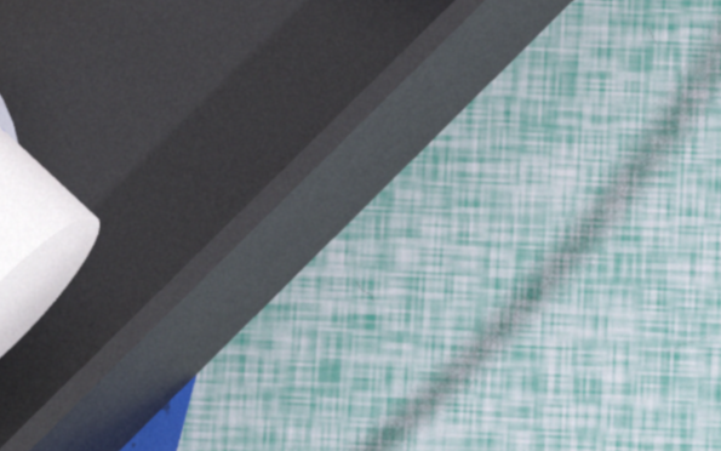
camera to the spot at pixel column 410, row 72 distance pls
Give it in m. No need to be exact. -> Relative to the camera, the spot at pixel column 410, row 72 sits at a depth of 1.7 m.
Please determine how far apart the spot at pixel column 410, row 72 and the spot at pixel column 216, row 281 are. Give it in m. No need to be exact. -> Going straight from the spot at pixel column 410, row 72 to the spot at pixel column 216, row 281 covers 0.1 m.
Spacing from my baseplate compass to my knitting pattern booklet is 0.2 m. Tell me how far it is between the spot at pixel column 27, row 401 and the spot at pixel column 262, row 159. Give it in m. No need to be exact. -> Measured in 3D, the distance from the spot at pixel column 27, row 401 to the spot at pixel column 262, row 159 is 0.1 m.
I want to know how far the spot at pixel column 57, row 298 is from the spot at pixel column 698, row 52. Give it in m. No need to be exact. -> In the real scene, the spot at pixel column 57, row 298 and the spot at pixel column 698, row 52 are separated by 0.2 m, point to point.
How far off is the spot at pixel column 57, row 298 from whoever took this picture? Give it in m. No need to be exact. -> Measured from the camera, the spot at pixel column 57, row 298 is 1.7 m away.
